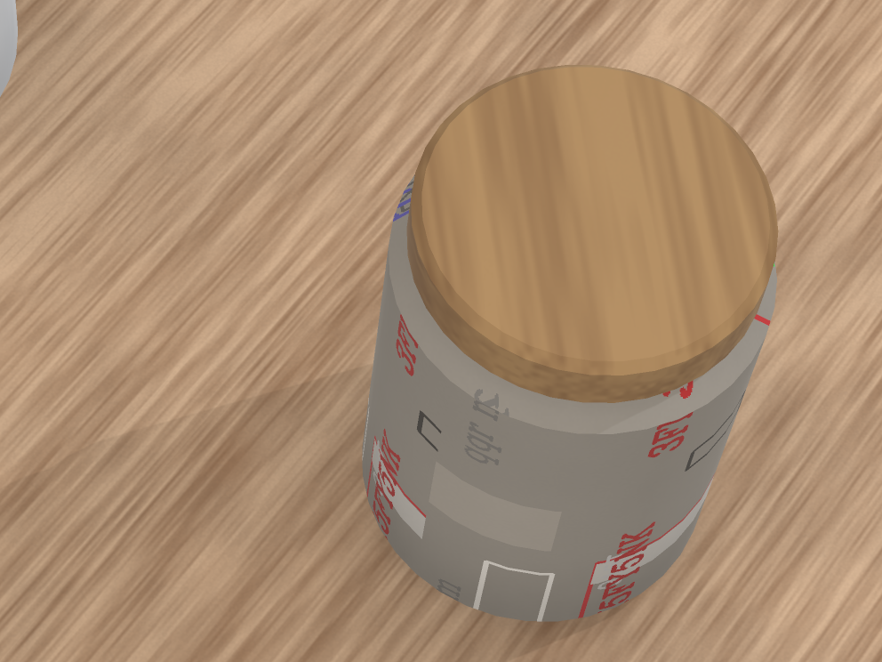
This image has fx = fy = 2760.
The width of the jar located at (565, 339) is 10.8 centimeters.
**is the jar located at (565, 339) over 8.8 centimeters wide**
Yes.

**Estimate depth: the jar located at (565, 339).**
73.8 centimeters.

